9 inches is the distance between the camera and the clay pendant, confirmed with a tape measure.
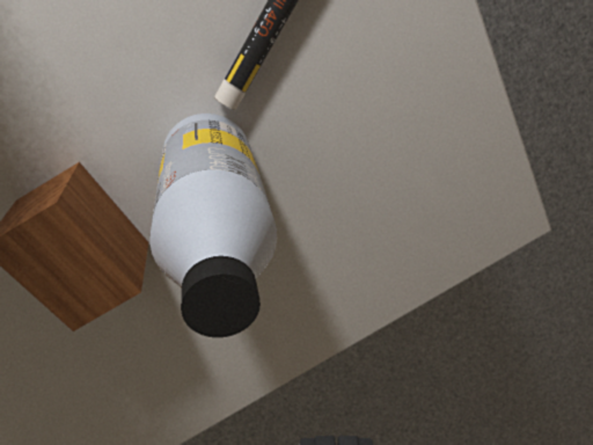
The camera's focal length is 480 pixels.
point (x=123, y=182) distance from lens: 12.8 inches
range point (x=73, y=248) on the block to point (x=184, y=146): 3.4 inches
